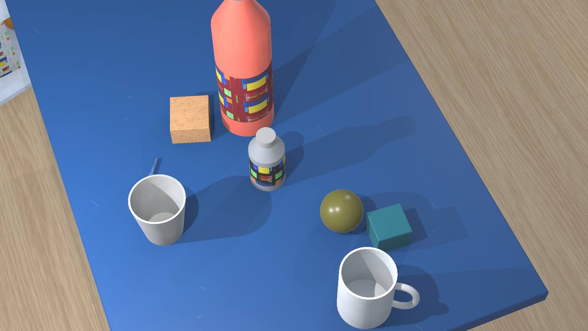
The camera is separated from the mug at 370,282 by 1.45 meters.
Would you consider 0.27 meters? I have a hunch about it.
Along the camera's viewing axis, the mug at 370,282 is 1.45 meters out.
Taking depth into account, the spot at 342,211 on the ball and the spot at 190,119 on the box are 0.3 meters apart.
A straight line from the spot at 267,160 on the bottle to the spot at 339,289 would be 0.23 meters long.
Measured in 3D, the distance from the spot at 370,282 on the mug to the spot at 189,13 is 0.62 meters.
